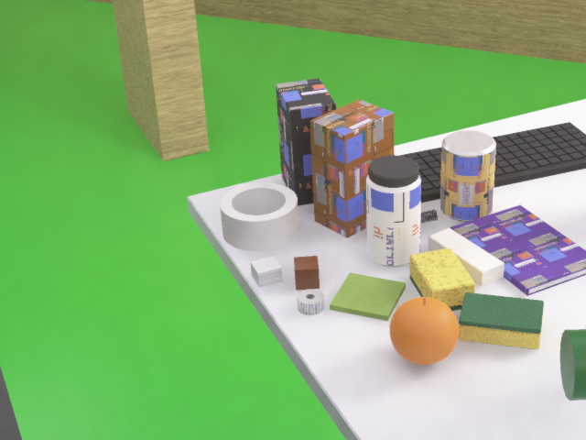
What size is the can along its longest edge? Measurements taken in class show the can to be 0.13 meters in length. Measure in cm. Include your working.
True size ~ 13.0 cm, as given
Answer: 13.0 cm
